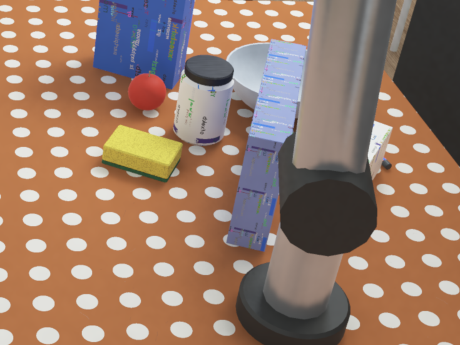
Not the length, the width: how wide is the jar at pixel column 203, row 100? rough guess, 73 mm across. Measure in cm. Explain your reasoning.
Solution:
Depth ≈ 140.3 cm
Endpoints: (177, 96), (229, 104)
Size in pixels = √((229 - 177)² + (104 - 96)²) = 53 px
Focal length ≈ 930 px
Actual size = depth · size in pixels / focal length = 140.3 · 53 / 930 = 8.0 cm
